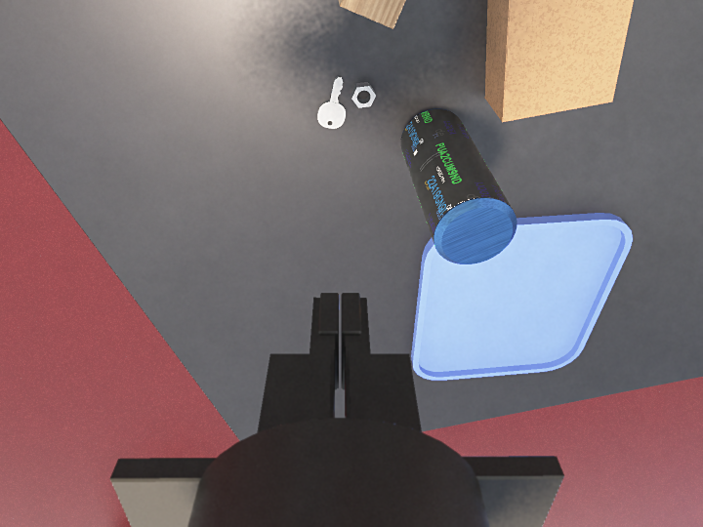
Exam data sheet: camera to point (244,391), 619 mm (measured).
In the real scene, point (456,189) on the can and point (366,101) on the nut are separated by 119 mm, point to point.
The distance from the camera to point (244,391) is 619 mm.
